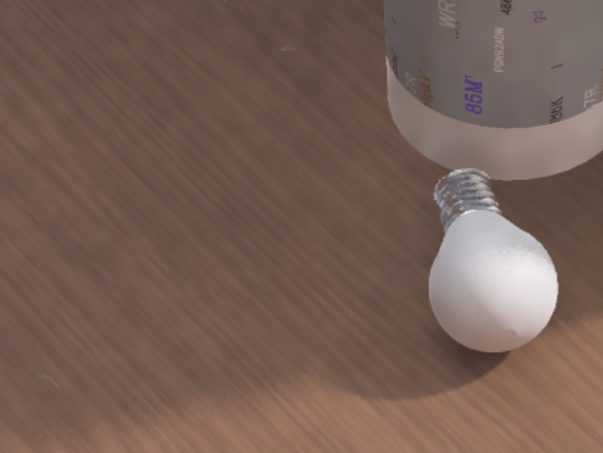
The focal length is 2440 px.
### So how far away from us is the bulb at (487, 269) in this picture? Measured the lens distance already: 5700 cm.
Roughly 44.8 cm. The 5700 cm figure must have the wrong number or unit.

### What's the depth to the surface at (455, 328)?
Around 45.4 cm

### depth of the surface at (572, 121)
Around 48.7 cm

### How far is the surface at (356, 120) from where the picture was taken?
Around 50.9 cm

